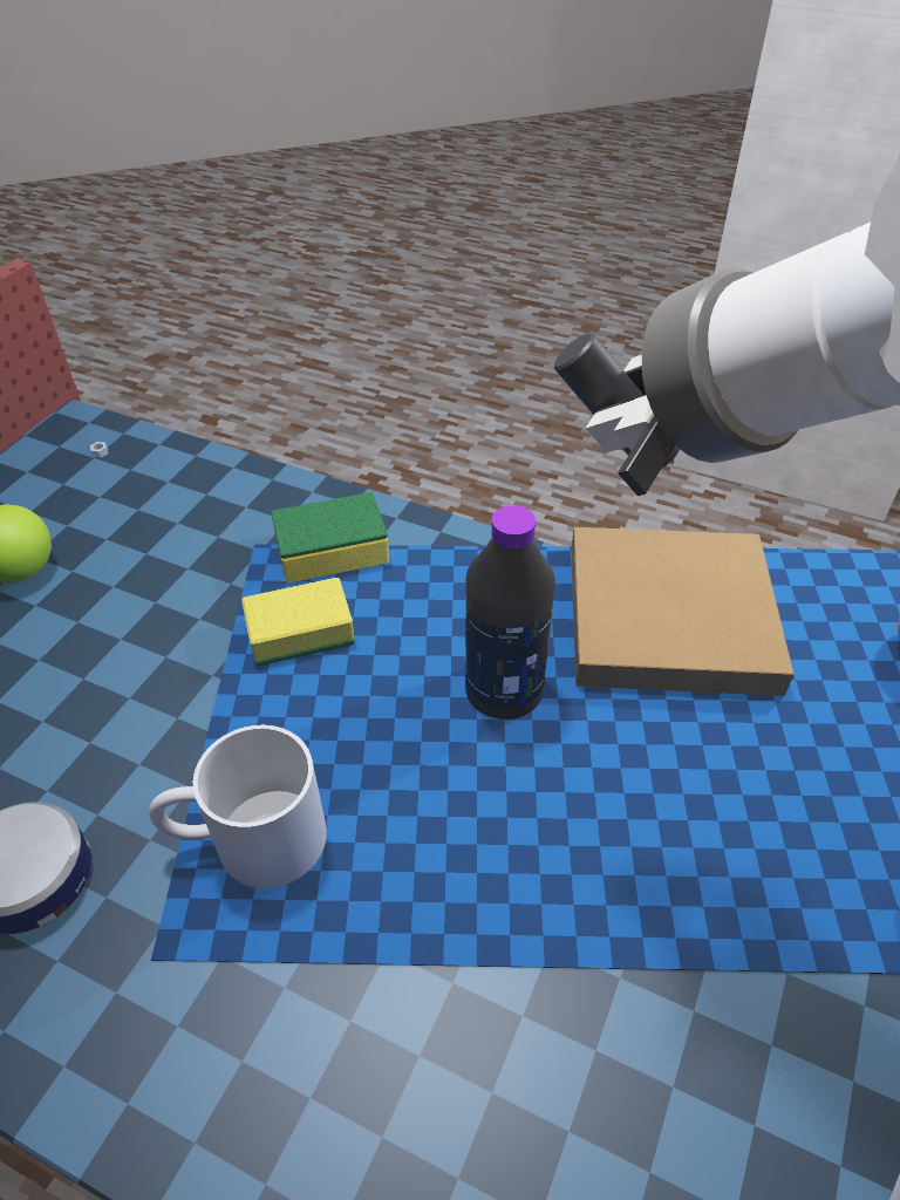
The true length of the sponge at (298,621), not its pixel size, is 8.5 centimetres.
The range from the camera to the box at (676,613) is 76.7 centimetres.
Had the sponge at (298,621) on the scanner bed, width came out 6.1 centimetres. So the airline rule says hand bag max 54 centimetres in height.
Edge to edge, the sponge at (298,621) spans 6.1 centimetres.
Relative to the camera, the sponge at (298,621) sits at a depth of 76.7 centimetres.
